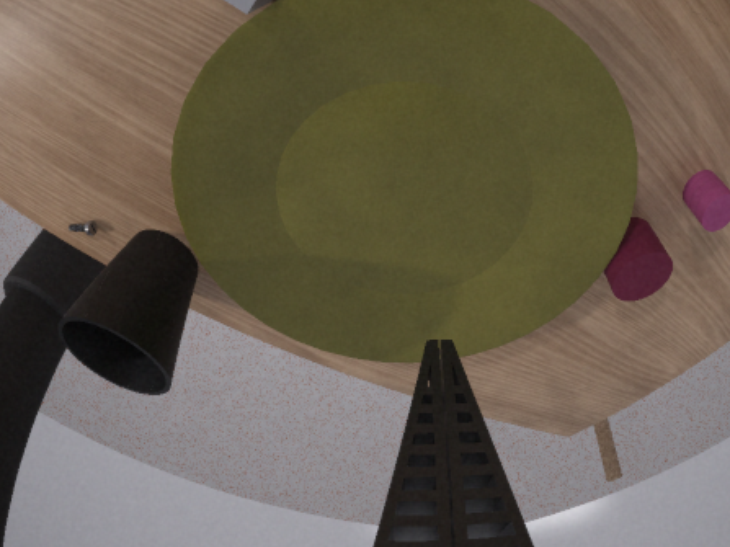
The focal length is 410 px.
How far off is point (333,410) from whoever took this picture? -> 199.3 centimetres or so.
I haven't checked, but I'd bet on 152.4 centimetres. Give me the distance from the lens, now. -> Approximately 199.3 centimetres.
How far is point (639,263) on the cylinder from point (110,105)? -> They're about 28.1 centimetres apart.
